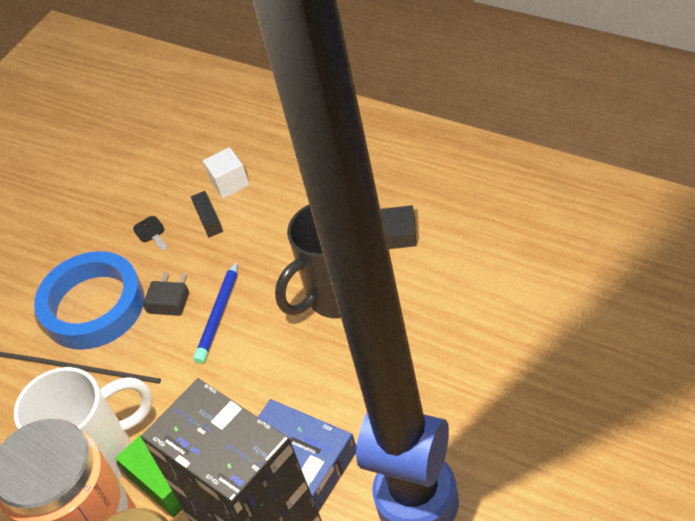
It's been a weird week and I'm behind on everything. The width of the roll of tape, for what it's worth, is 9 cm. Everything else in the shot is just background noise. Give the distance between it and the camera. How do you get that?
Real size ≈ 9.0 cm (as stated)
Edges: (41, 324), (137, 276)
Size in the image = √((137 − 41)² + (324 − 276)²) = 107 px
Focal length ≈ 1190 px
Depth = focal length × real size / size in the image = 1190 × 9.0 / 107 = 100.1 cm
